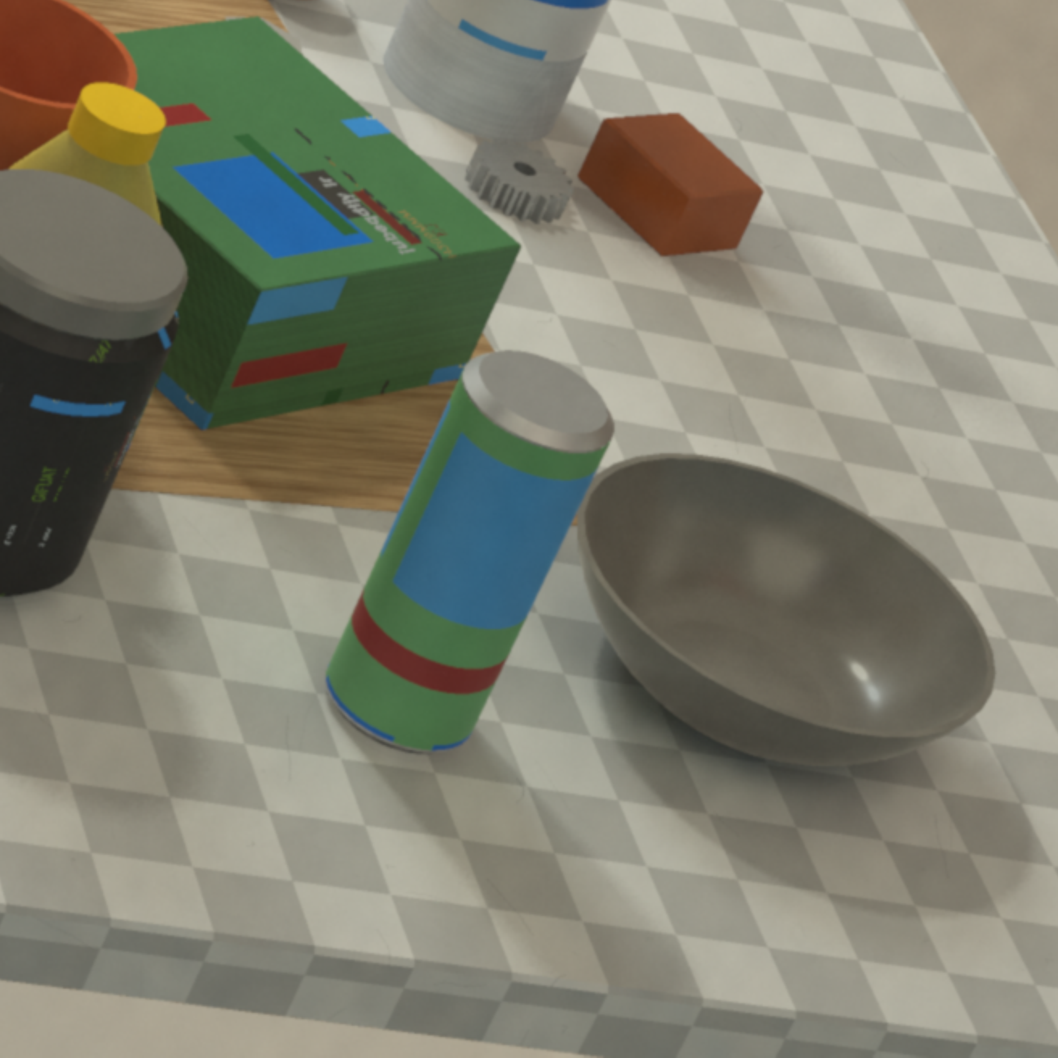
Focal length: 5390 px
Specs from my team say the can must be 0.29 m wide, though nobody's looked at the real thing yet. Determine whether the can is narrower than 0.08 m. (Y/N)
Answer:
Y.
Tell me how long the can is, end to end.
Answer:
0.14 m.
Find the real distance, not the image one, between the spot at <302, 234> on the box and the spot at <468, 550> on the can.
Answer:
0.22 m.
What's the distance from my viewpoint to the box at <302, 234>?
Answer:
1.93 m.
